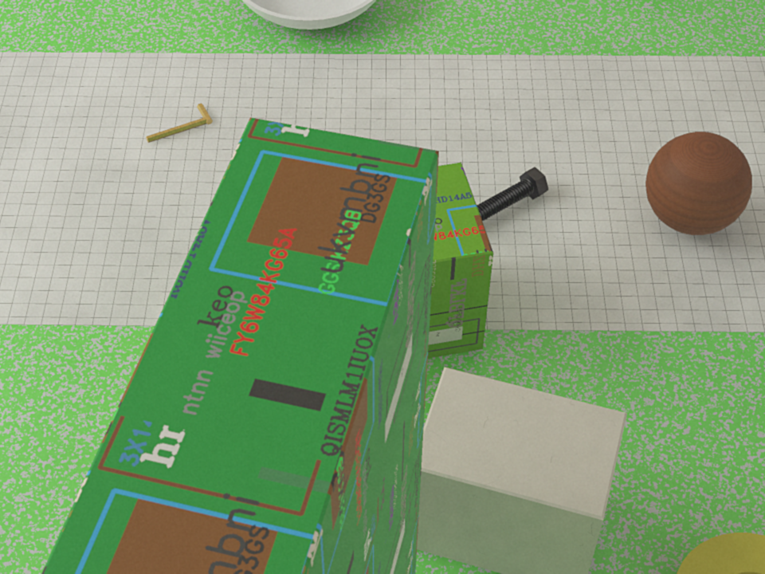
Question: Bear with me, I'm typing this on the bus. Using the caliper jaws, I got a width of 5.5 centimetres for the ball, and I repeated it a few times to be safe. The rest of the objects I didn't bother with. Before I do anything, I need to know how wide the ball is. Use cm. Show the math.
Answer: True size ≈ 5.5 cm (given)
Answer: 5.5 cm
